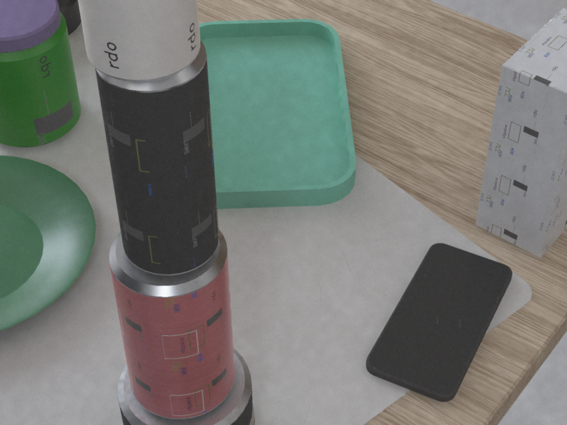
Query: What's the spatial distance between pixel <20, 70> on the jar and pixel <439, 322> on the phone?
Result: Approximately 0.396m
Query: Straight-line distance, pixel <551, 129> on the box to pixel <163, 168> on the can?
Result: Approximately 0.354m
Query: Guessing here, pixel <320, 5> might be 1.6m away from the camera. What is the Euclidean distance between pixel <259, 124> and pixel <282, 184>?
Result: Approximately 0.081m
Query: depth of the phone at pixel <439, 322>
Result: Approximately 0.811m
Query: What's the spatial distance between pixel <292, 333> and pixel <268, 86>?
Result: Approximately 0.293m
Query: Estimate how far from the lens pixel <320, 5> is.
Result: Approximately 1.123m
